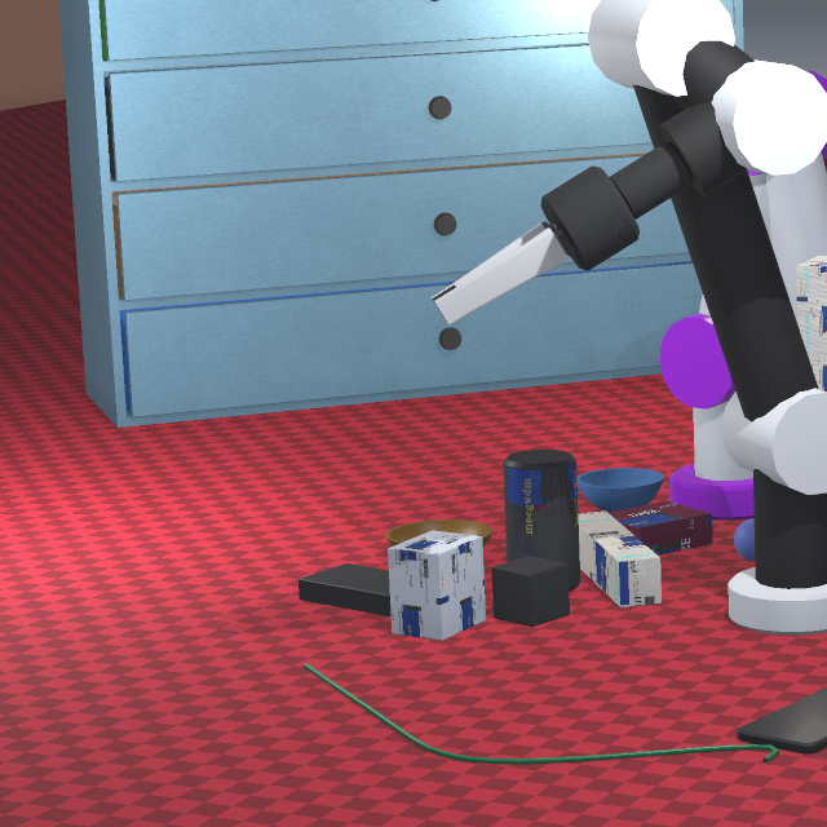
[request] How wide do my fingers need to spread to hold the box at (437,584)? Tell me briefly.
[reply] roughly 0.08 m
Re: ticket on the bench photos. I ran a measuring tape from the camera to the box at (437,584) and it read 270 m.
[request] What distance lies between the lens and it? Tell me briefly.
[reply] 270 m can't be right. It looks like about 2.48 m.
